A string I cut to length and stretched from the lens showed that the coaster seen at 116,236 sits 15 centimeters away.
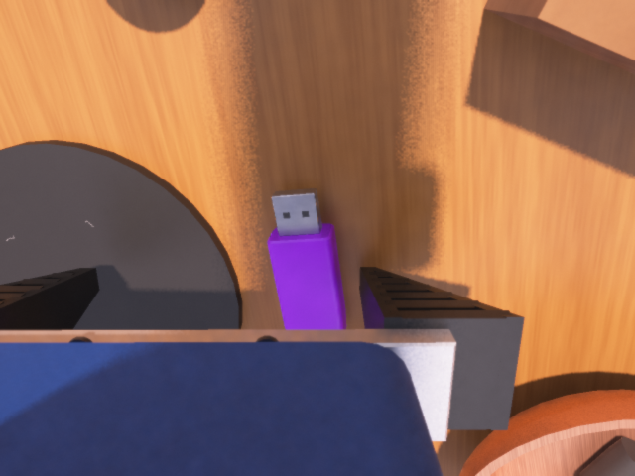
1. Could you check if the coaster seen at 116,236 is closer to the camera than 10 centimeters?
No
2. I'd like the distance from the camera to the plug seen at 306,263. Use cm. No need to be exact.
Approximately 14 centimeters
